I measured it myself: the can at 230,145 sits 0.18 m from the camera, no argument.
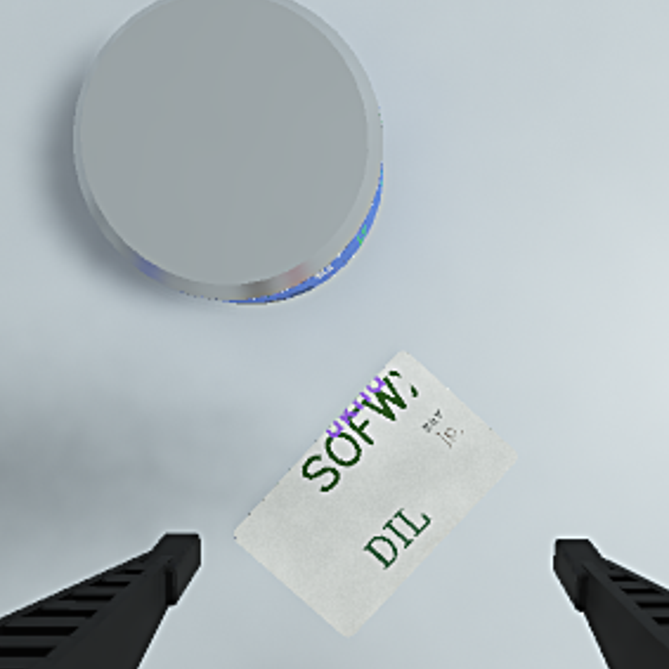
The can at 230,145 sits 0.18 m from the camera.
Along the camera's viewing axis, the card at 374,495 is 0.214 m out.
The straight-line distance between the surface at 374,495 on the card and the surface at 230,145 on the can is 0.125 m.
